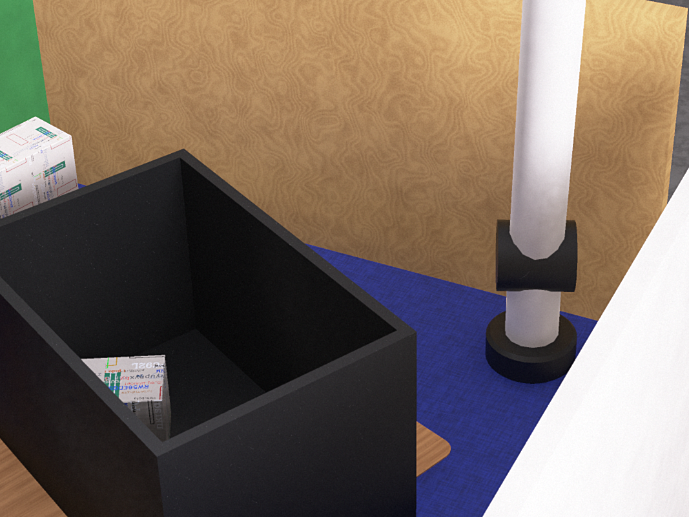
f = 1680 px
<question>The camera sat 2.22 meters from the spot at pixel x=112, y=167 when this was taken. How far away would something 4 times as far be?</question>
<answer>8.88 meters</answer>
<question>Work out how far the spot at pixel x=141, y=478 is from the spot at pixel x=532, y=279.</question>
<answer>0.49 meters</answer>
